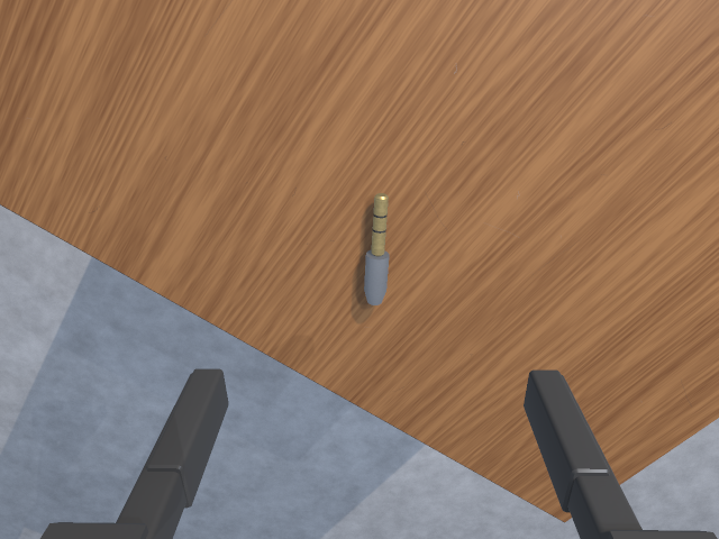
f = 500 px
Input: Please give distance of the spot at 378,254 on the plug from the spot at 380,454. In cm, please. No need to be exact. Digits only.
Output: 137
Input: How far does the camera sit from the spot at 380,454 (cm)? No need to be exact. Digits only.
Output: 149
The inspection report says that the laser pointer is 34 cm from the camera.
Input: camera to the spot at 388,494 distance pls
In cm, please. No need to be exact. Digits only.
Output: 158
